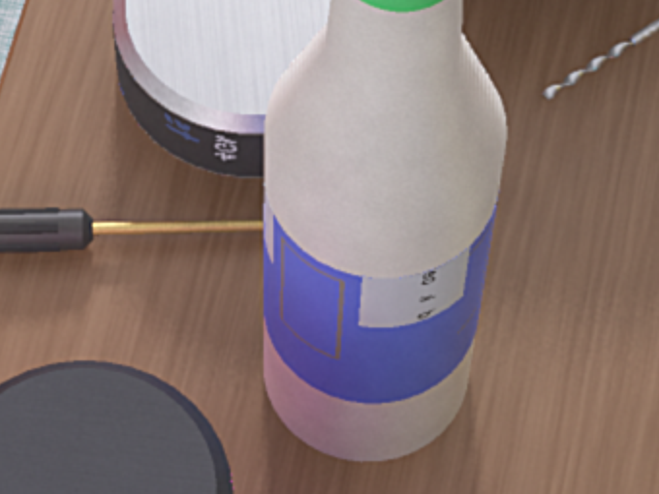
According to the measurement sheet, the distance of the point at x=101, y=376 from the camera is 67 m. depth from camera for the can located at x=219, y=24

80.7 centimeters

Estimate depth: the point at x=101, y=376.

About 67 centimeters, going by the photo. Is 67 m a typo?

